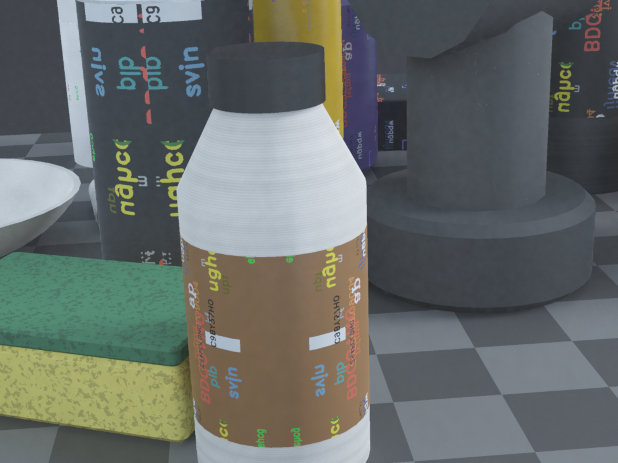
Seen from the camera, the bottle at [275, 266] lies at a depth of 10 inches.
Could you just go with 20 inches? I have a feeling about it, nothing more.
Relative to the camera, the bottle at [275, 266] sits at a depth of 10 inches.
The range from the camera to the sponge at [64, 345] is 12 inches.
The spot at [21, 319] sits 12 inches from the camera.
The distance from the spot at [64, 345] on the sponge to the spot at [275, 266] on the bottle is 3 inches.
